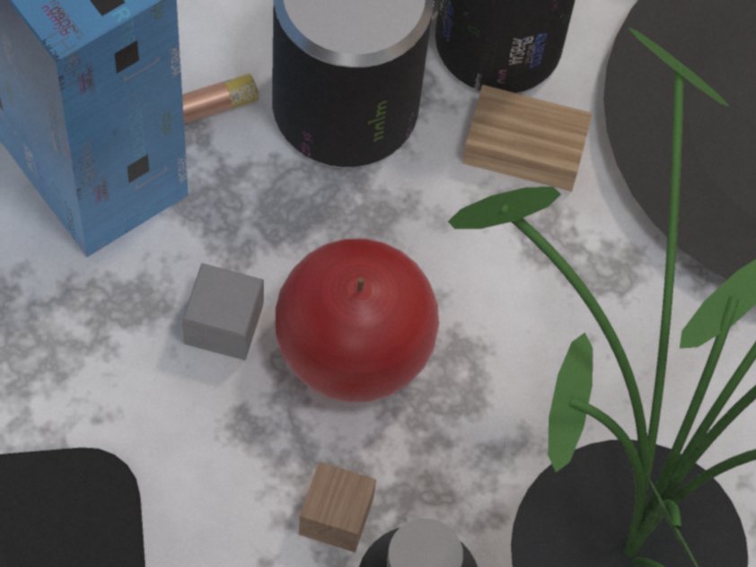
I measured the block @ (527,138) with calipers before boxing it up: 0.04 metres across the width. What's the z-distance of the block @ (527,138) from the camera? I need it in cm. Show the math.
Physical span ≈ 4.0 cm (as stated)
Opposite edges: (516, 177), (536, 99)
Span in pixels = √((536 − 516)² + (177 − 99)²) = 81 px
Focal length ≈ 2290 px
Distance from the camera = focal length × physical span / span in pixels = 2290 × 4.0 / 81 = 113.1 cm
